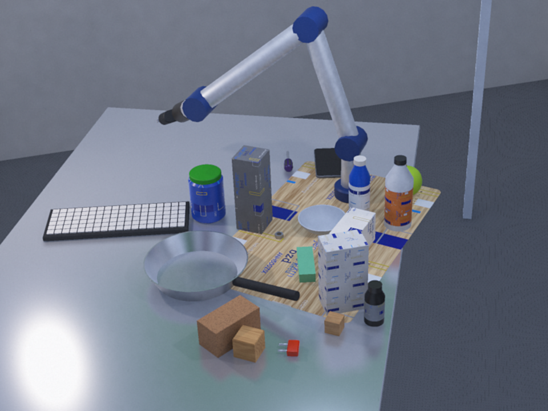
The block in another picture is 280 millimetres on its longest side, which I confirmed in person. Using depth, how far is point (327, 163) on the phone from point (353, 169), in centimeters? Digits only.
29
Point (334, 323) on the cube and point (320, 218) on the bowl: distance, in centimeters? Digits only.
44
